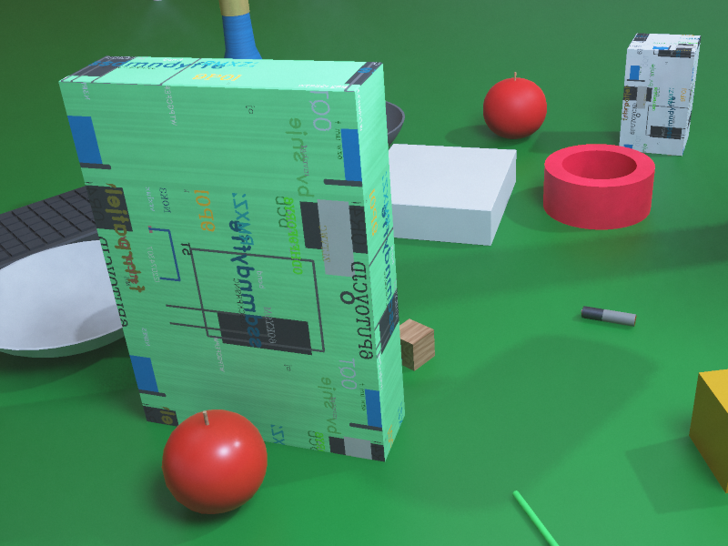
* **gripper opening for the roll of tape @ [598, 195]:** 108 mm
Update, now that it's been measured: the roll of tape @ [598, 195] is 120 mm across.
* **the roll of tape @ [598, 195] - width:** 120 mm
